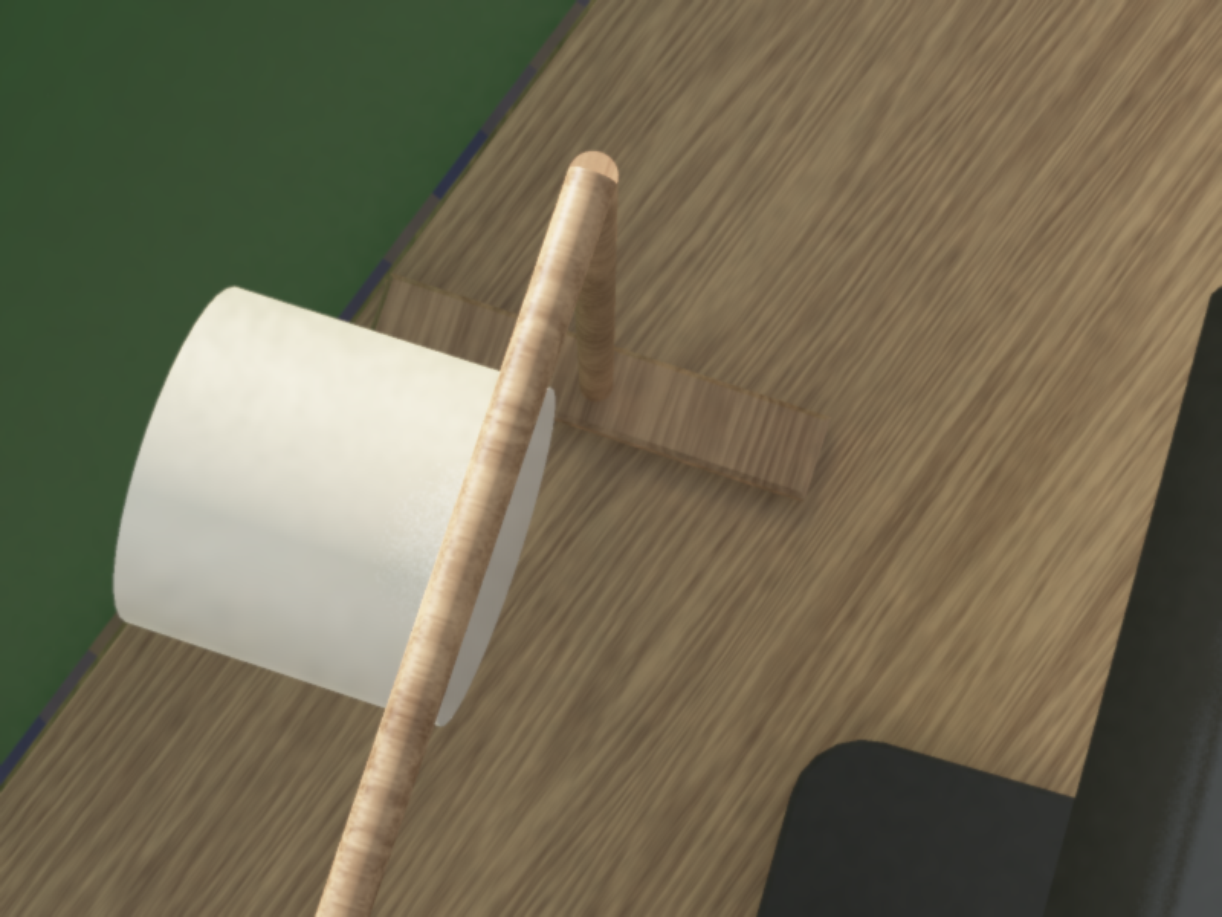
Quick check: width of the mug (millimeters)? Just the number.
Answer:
76
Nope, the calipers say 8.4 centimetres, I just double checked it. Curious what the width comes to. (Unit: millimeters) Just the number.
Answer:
84
